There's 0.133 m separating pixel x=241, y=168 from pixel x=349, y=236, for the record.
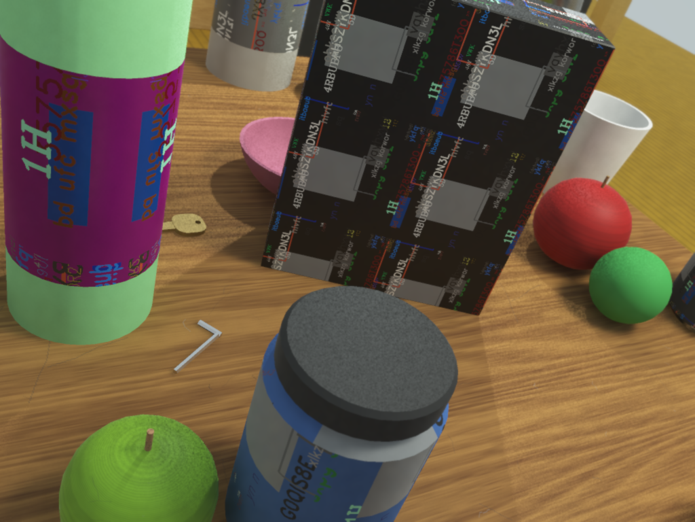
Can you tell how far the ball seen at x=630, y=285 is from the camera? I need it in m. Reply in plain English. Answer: Depth: 0.416 m.
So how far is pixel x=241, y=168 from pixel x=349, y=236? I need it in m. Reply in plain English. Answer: I get 0.133 m.
